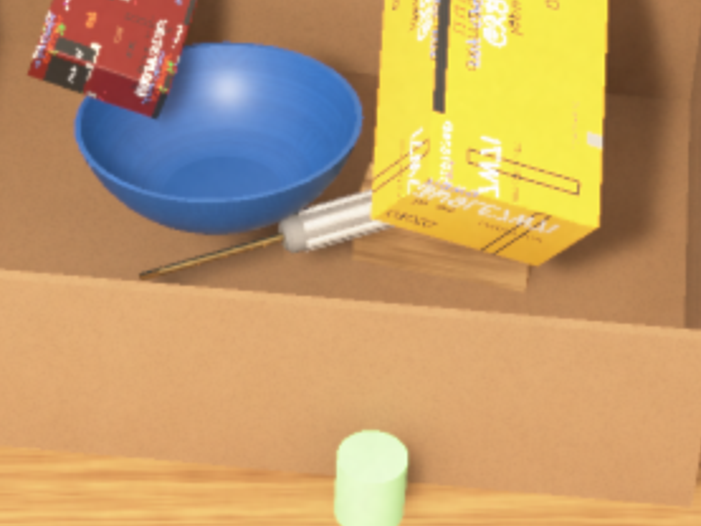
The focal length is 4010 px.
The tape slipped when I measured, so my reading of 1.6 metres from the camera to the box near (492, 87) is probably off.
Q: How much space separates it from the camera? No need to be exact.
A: Approx. 2 metres
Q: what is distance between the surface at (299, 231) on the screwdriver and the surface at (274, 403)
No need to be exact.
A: Approx. 0.1 metres
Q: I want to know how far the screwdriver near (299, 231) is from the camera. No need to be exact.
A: Approx. 2 metres
